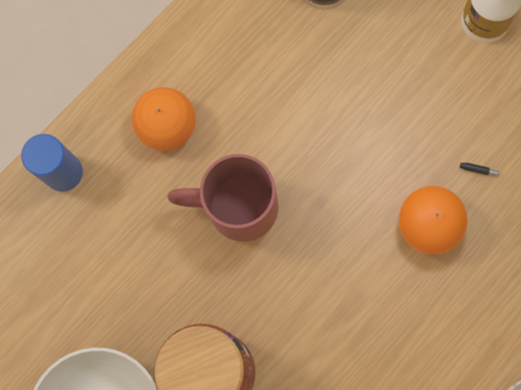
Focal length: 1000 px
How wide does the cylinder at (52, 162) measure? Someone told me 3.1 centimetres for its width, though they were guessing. about 3.9 centimetres
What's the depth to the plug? about 105.4 centimetres
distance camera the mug about 105.2 centimetres
